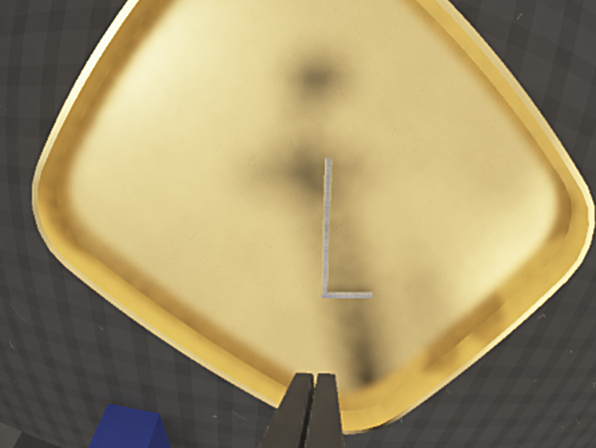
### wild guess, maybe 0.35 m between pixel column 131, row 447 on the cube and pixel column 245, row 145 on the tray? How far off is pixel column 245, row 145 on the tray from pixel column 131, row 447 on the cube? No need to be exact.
0.21 m

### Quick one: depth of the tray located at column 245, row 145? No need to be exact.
0.16 m

